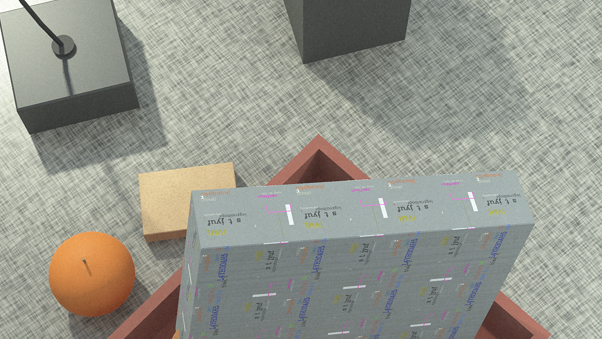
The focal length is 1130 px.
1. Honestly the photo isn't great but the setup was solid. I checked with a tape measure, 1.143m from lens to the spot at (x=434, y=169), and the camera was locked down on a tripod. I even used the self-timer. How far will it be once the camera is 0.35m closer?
0.793m
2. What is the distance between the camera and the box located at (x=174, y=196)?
around 1.108m
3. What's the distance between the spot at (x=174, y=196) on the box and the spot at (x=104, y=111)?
around 0.124m
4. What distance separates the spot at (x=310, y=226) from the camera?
around 0.828m
